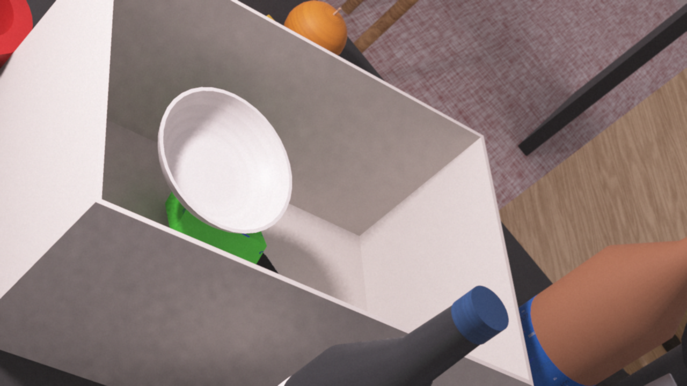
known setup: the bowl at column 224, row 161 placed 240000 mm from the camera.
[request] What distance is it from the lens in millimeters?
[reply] It looks closer to 1038 mm, so I'd double-check that 240000 mm.
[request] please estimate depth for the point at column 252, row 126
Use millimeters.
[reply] About 1049 mm.
